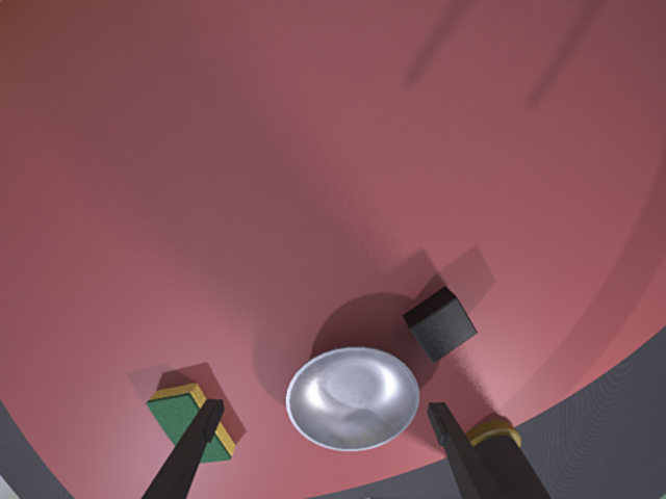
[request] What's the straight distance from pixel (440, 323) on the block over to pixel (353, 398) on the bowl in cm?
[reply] 12.3 centimetres
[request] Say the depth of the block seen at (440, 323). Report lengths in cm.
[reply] 27 centimetres
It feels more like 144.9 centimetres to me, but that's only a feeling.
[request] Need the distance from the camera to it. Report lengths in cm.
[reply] 27 centimetres
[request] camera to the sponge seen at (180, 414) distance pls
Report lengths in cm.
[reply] 30 centimetres
